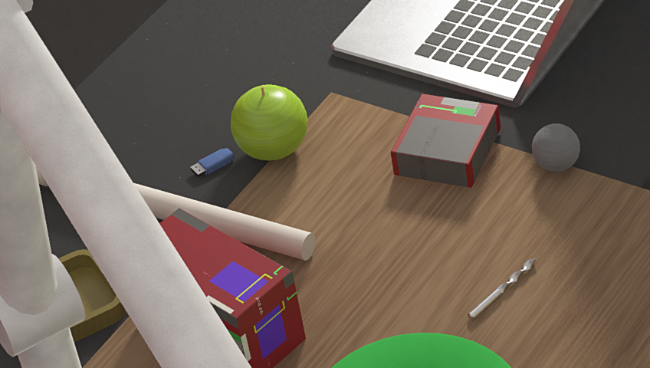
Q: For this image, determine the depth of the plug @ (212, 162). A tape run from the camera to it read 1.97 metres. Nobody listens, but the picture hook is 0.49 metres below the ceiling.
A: The stated value is 1.97 metres.
